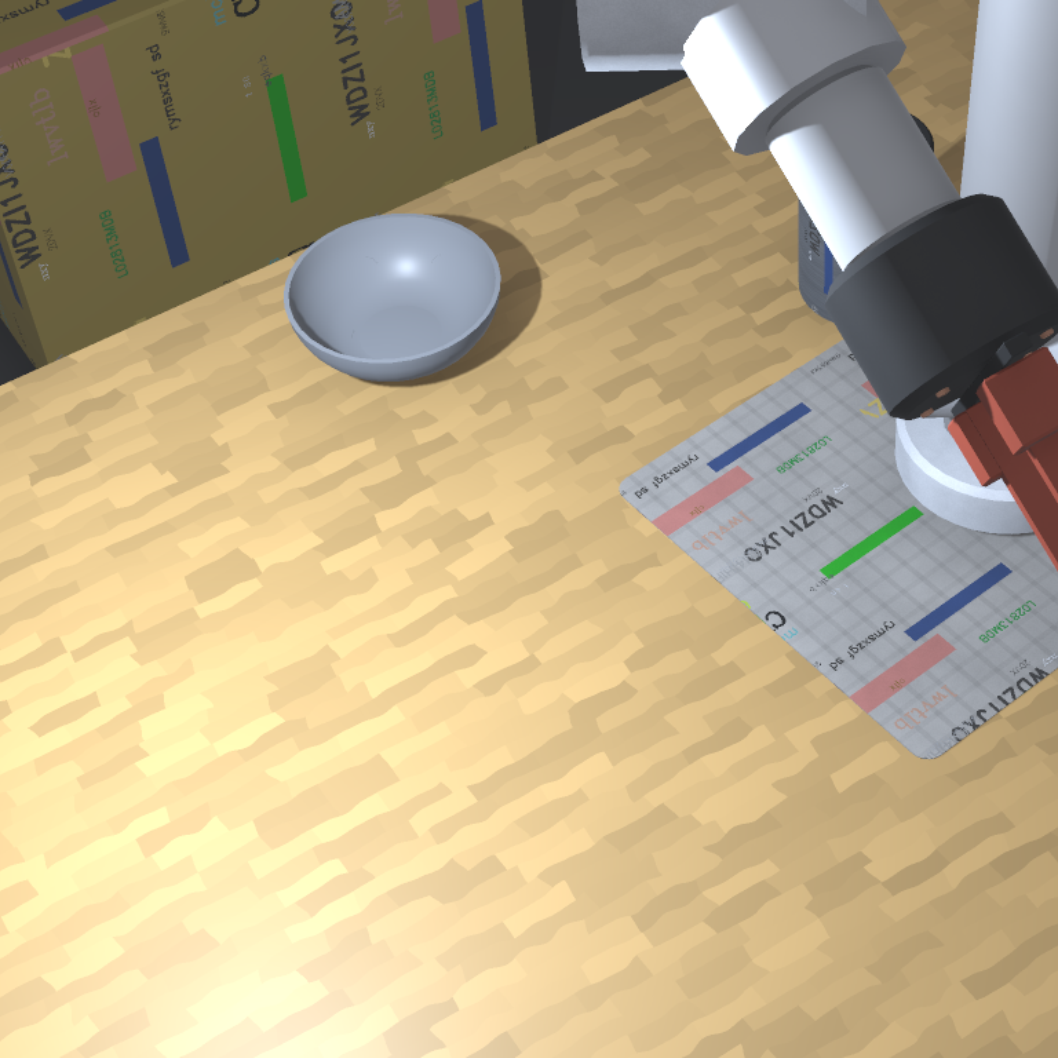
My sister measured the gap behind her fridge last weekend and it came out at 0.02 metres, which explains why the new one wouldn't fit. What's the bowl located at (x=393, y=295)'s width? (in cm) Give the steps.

Depth ≈ 142.8 cm
Edges: (284, 297), (498, 297)
Size in the image = 498 - 284 = 214 px
Focal length ≈ 2410 px
Real size = depth × size in the image / focal length = 142.8 × 214 / 2410 = 12.7 cm
